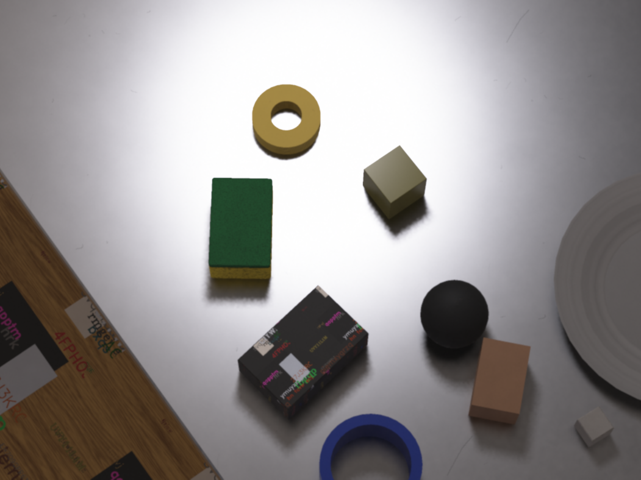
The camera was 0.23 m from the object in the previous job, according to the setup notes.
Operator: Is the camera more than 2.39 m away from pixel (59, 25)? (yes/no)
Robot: No
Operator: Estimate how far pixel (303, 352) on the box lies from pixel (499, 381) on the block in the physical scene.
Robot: 0.19 m
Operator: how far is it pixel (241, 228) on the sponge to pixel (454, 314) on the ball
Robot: 0.23 m
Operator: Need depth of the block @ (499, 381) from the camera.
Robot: 1.71 m
